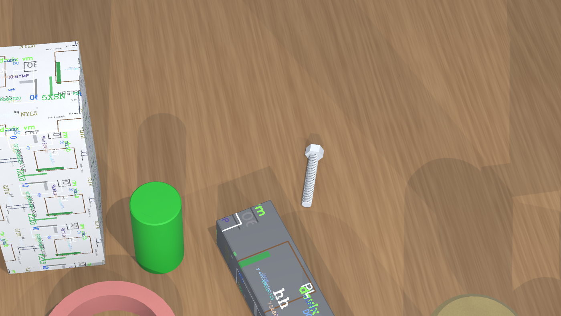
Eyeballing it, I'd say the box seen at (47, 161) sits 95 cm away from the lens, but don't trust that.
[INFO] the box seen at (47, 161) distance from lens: 79 cm
